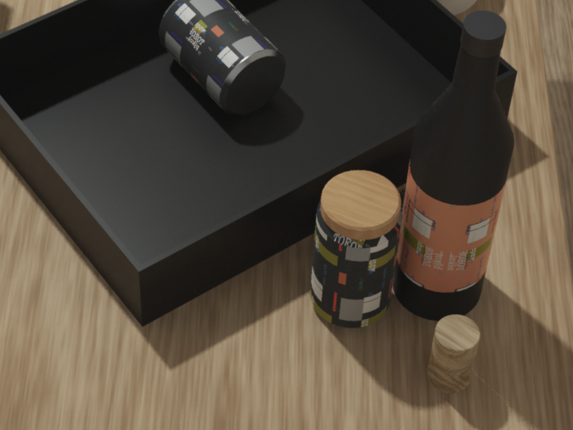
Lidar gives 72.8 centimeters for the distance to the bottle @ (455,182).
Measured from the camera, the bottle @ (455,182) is 72.8 centimeters away.
